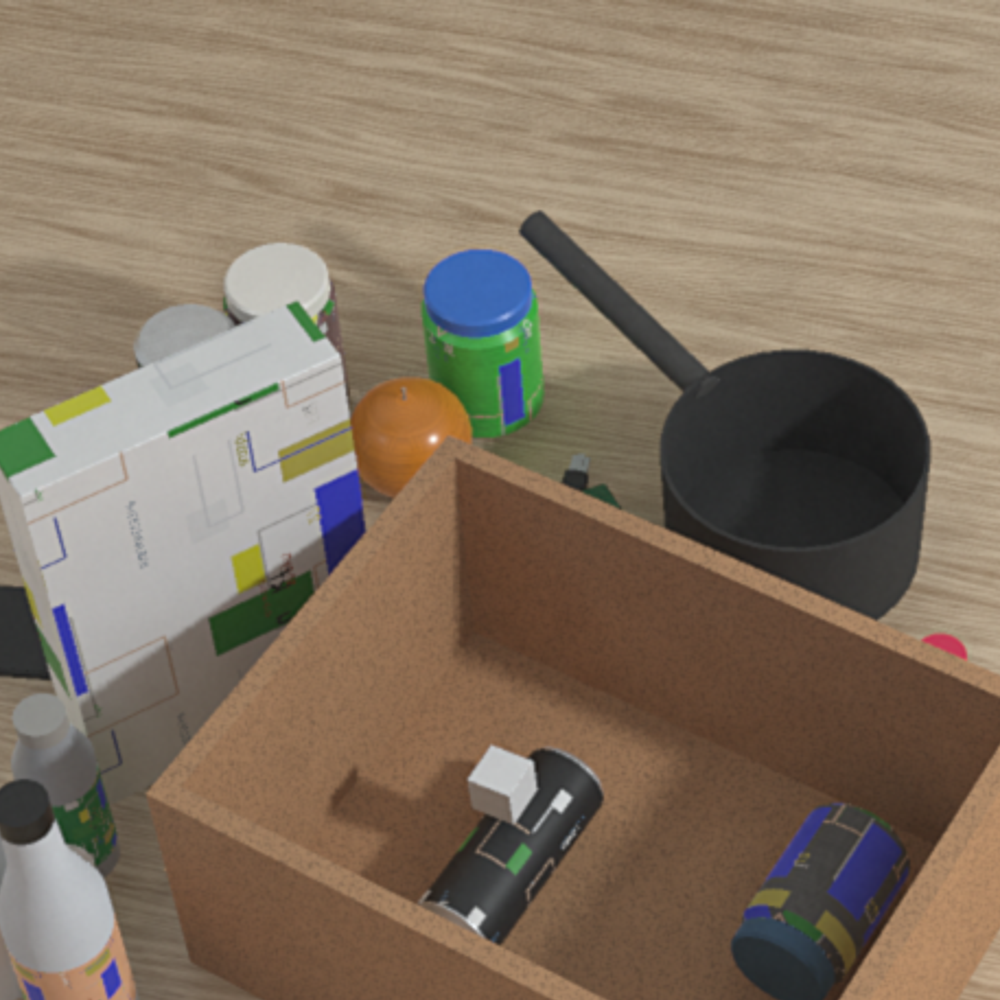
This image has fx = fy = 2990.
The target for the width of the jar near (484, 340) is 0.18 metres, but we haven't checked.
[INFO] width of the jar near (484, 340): 0.08 metres
